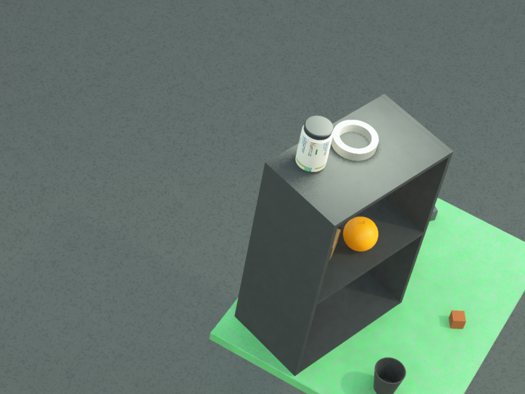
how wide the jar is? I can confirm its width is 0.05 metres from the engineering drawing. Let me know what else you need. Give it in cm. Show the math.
True span = 5.0 cm, as given
There's nothing to calculate: the width is 5.0 cm.
